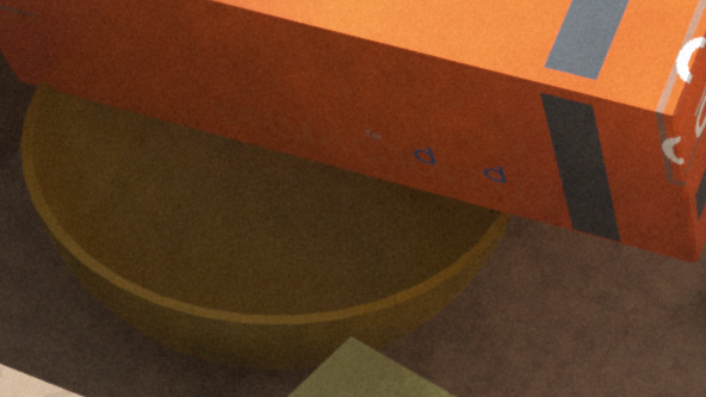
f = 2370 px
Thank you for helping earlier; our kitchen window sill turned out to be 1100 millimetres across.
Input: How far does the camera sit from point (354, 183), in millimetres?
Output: 701
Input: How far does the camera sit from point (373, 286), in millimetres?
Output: 674
